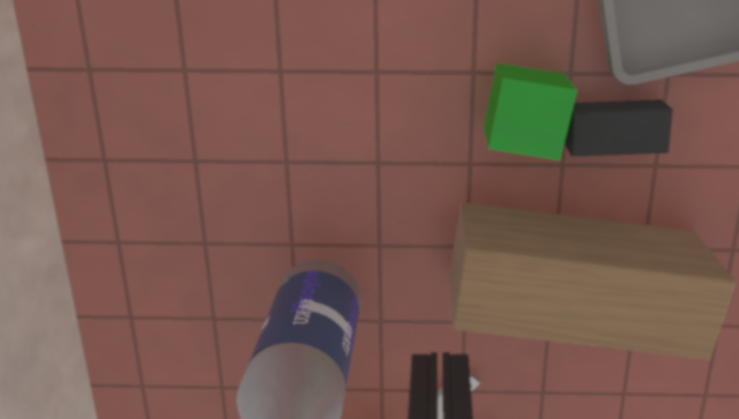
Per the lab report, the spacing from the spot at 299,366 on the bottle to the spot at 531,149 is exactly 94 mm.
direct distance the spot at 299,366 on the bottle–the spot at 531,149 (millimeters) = 94
